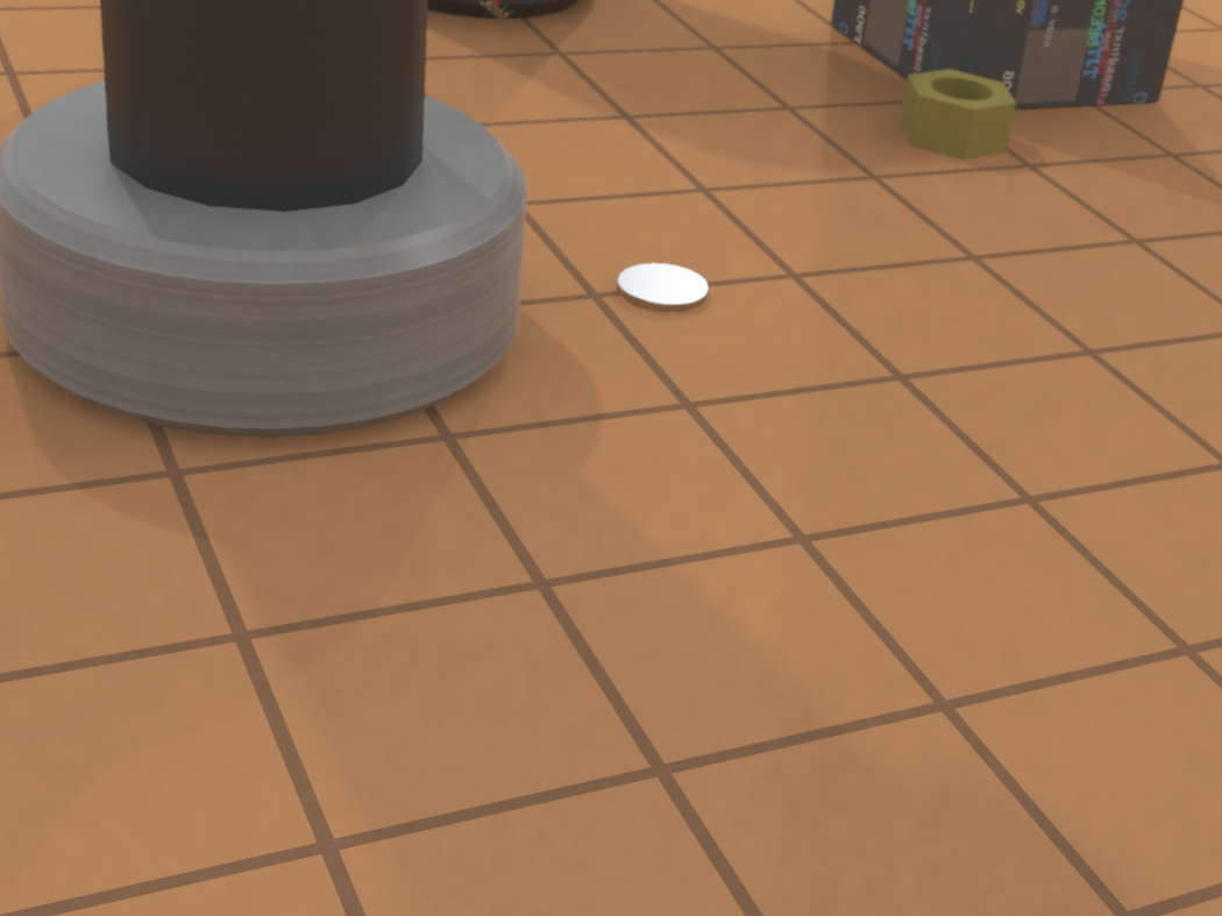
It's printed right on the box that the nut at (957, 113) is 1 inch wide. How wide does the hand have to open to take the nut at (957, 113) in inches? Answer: 1 inch
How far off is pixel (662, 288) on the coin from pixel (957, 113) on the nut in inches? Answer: 4.4 inches
